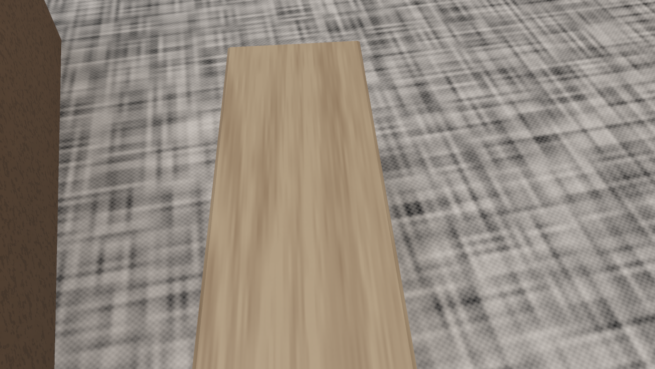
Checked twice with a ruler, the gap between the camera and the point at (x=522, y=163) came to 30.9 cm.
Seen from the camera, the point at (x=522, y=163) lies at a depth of 30.9 cm.
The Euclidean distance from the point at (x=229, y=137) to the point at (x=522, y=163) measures 17.7 cm.
